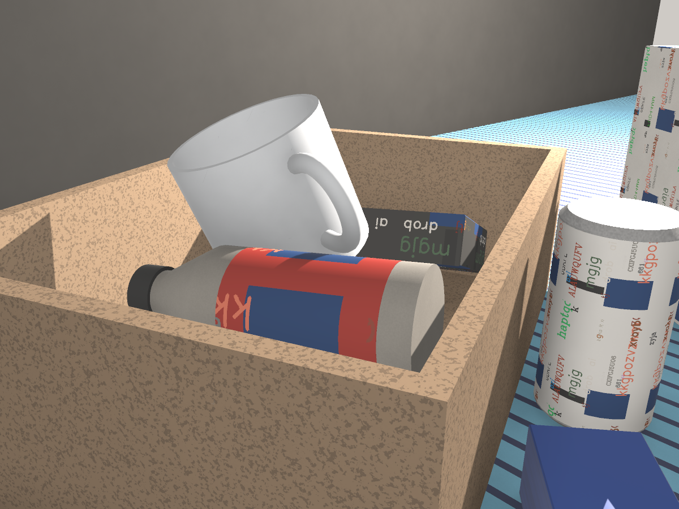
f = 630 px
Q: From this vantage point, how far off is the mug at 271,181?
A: 12.3 inches, roughly.
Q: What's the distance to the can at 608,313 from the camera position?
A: That's 12.5 inches.
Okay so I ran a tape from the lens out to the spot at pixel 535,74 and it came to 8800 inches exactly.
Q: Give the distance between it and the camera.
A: It looks closer to 55.3 inches, so I'd double-check that 8800 inches.
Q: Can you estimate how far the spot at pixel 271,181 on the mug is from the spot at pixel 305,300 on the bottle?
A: My estimate is 2.9 inches.
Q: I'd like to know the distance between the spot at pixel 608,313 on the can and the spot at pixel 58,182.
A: Approximately 24.3 inches.
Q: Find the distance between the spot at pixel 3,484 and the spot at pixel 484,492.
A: 8.7 inches
